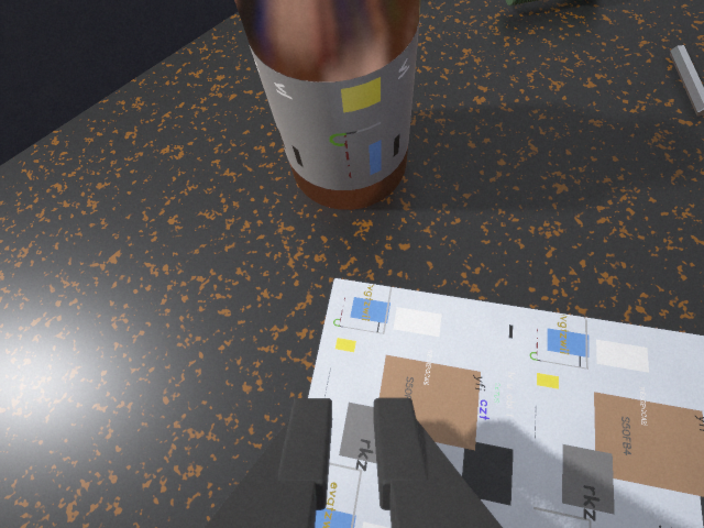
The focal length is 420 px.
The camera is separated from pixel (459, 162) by 18cm.
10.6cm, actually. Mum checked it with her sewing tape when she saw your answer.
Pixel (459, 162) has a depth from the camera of 10.6cm.
